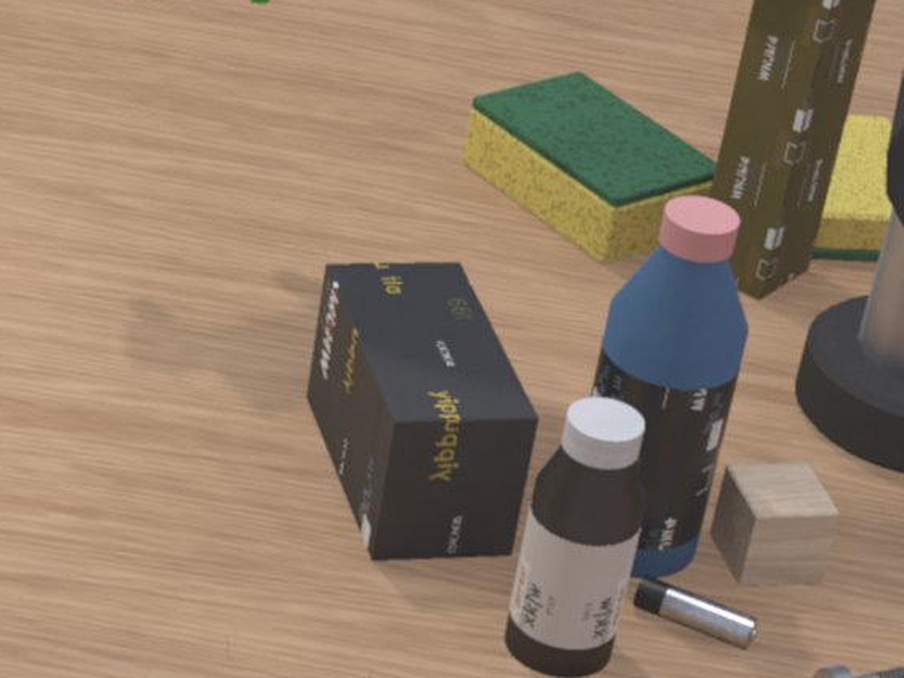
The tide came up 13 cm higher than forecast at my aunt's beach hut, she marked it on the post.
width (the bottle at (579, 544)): 4.3 cm.
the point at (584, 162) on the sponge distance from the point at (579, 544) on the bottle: 36.6 cm.
